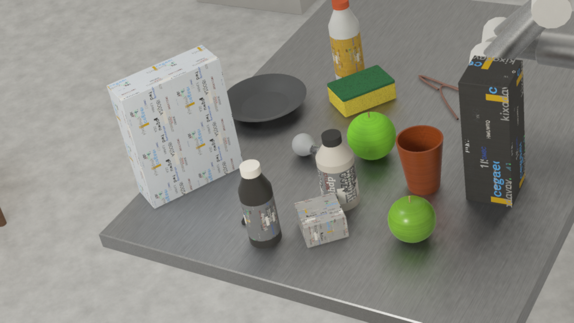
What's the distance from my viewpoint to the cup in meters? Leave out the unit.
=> 1.51
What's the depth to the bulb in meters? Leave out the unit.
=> 1.66
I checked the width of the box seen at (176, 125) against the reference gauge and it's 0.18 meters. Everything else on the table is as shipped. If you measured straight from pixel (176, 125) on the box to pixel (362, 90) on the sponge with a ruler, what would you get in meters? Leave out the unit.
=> 0.36
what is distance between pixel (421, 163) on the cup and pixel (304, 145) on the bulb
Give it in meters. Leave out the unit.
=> 0.24
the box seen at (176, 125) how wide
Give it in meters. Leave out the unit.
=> 0.18
